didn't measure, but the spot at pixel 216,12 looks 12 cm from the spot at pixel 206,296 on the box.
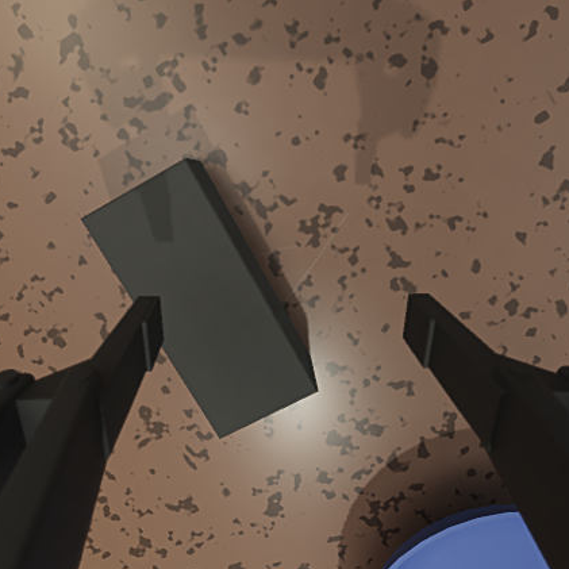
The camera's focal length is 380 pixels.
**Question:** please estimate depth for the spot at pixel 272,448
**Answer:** 22.4 cm

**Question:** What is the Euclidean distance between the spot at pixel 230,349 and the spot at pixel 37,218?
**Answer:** 11.8 cm

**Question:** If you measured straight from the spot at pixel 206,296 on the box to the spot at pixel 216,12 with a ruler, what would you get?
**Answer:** 12.7 cm

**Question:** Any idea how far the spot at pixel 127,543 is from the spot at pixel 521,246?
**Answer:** 27.4 cm

